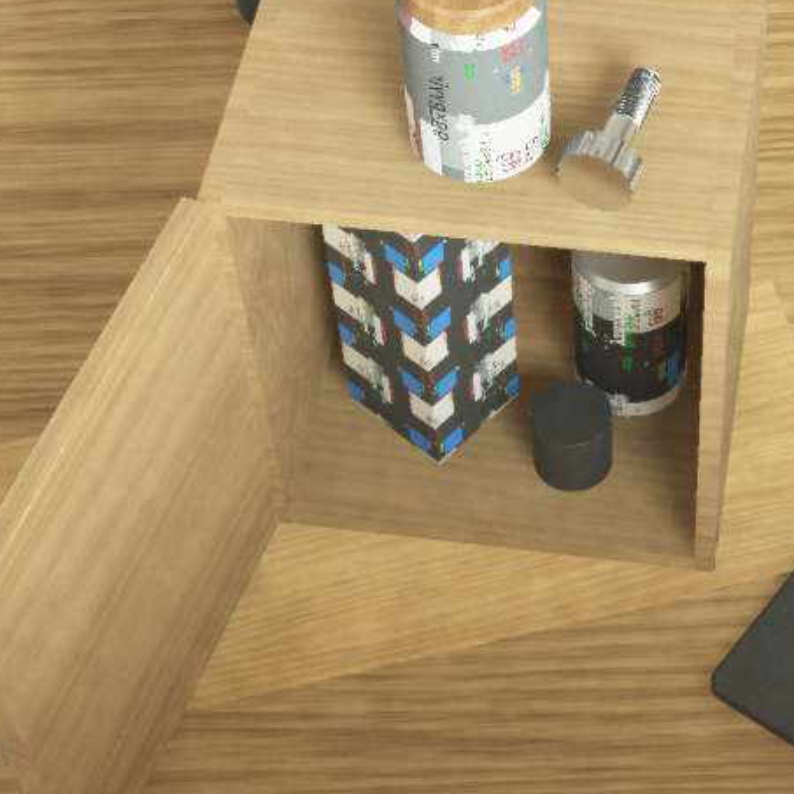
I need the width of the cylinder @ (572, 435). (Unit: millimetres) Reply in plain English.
Probably around 43 mm.
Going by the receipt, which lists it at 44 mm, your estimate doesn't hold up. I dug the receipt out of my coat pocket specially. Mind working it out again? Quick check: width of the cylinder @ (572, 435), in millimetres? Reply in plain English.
No need to estimate: it's 44 mm.
